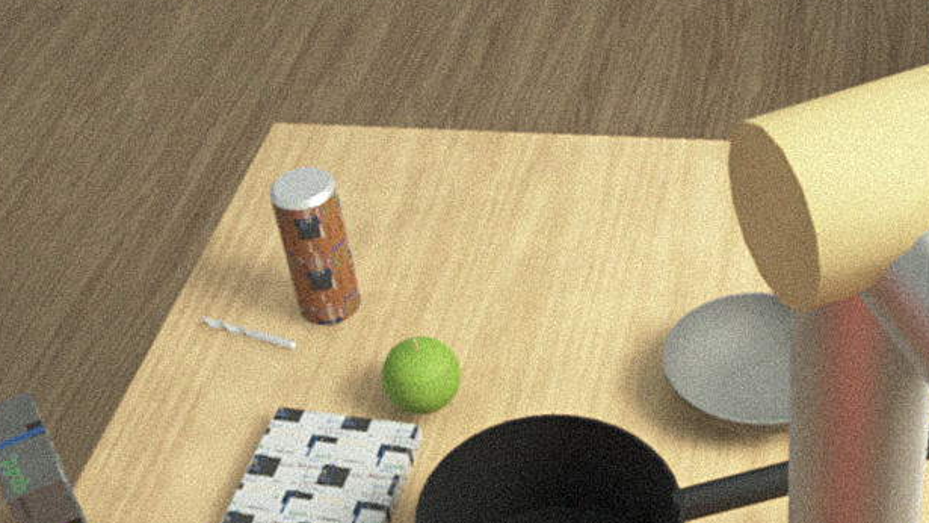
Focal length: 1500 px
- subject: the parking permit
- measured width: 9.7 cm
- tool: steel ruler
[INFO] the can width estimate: 5 cm.
